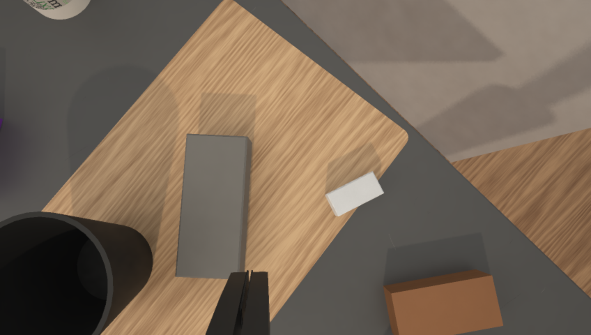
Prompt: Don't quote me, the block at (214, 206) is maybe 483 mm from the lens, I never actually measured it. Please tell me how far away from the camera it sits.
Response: ~245 mm

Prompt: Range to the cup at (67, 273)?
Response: ~256 mm

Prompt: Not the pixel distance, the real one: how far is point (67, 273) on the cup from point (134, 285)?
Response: ~72 mm

